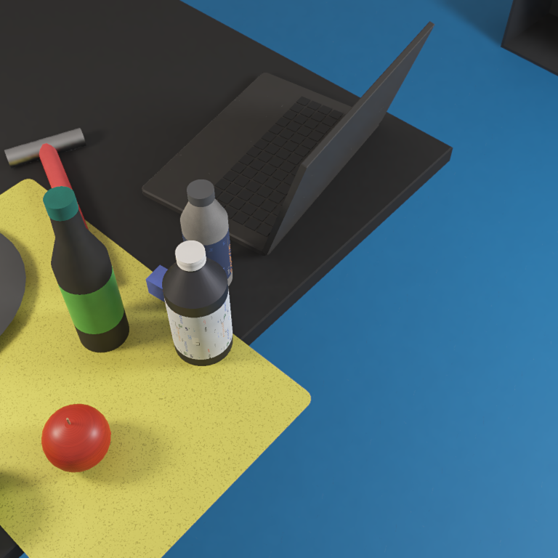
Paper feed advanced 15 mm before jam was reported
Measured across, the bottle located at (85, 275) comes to 58 mm.
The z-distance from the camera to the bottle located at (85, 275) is 765 mm.
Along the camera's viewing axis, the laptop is 1064 mm out.
